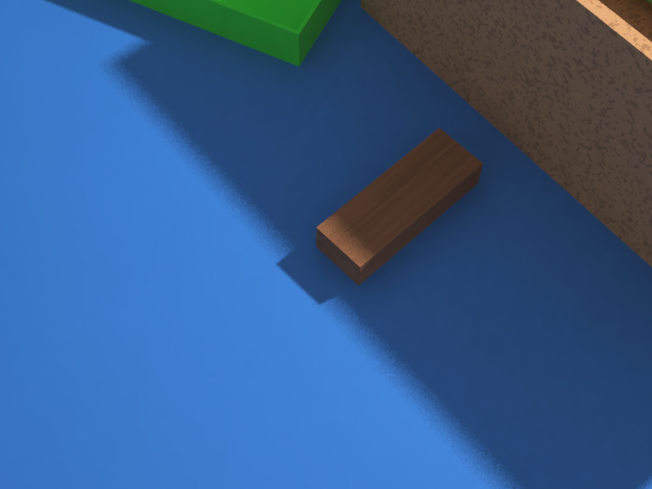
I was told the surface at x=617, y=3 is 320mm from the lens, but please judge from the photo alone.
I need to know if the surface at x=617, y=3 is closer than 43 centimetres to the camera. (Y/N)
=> N
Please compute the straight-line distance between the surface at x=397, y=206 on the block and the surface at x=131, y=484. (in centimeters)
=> 18.4 centimetres
